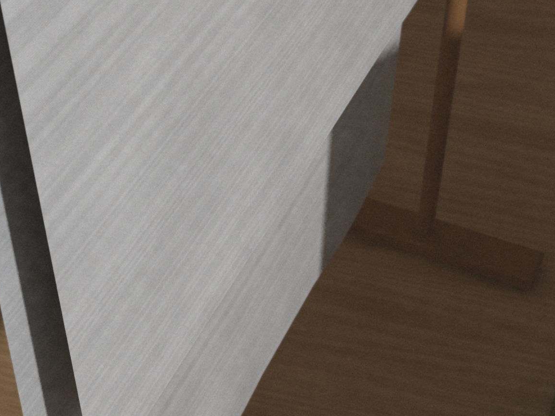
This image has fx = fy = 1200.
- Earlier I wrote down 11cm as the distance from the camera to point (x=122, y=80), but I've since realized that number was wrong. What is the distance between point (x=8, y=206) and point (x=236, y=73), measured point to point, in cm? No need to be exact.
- ~10cm.
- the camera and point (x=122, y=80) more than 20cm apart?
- Yes.
